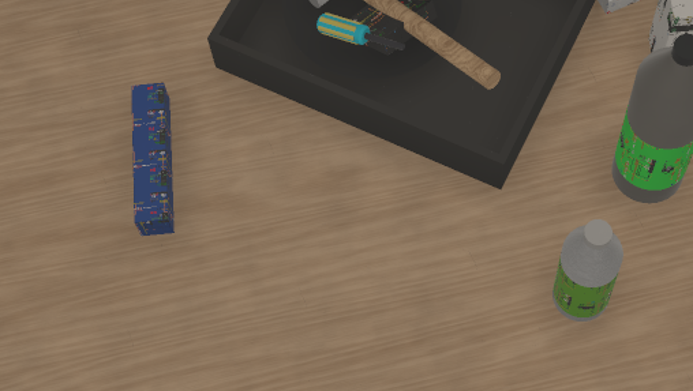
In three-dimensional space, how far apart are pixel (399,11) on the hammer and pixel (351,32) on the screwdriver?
0.07 m

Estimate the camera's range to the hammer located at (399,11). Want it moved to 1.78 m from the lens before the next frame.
1.8 m

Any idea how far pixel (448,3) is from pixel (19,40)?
0.56 m

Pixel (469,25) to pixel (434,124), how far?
0.15 m

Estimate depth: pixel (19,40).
1.89 m

